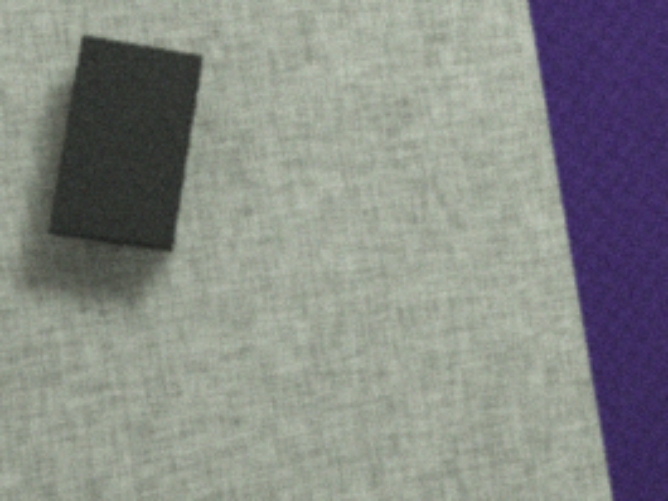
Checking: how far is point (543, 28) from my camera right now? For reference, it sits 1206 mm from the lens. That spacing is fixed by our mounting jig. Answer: 1206 mm
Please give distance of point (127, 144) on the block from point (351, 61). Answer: 103 mm
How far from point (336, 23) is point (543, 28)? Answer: 793 mm
